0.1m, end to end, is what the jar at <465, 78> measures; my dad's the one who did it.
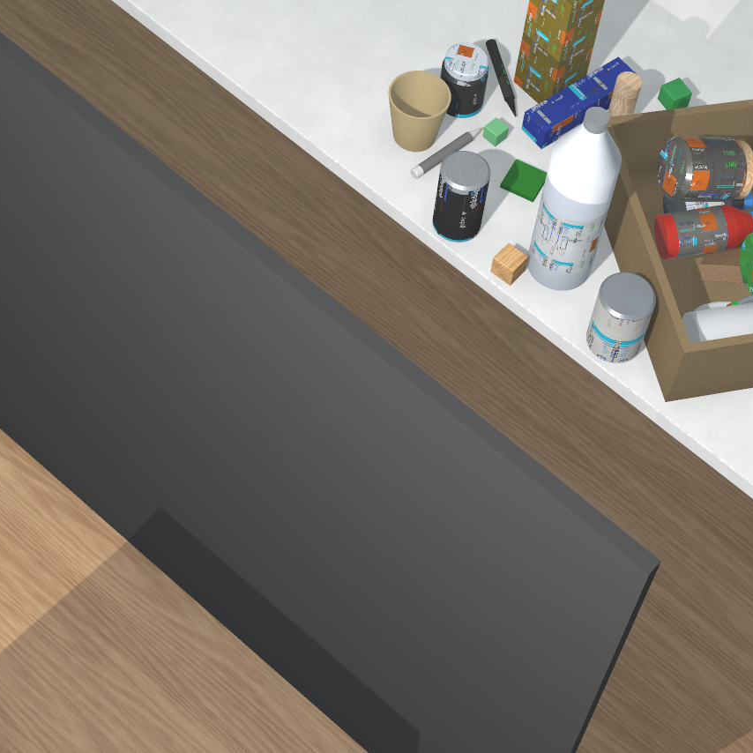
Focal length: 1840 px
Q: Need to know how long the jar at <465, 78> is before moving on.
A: 0.1m.
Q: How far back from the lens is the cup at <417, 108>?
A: ~2.48m.
